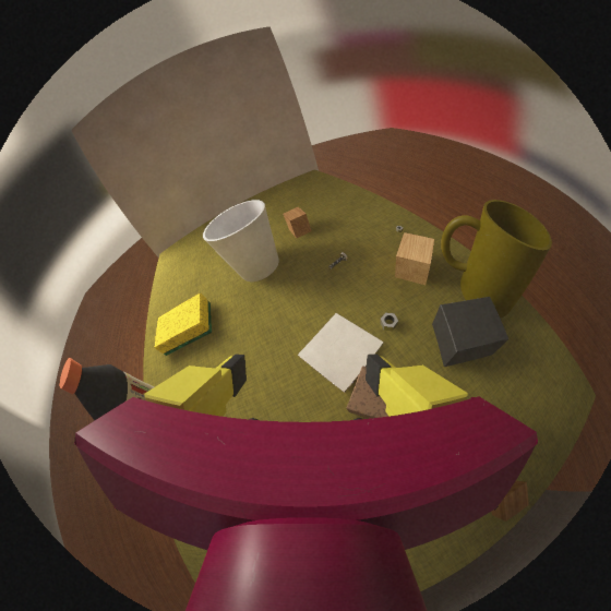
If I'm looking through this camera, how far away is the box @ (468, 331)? 0.143 m.
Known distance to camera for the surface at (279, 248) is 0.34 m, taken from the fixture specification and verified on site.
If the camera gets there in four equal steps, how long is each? 0.085 m.
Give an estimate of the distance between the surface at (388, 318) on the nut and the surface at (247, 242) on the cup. 0.185 m.
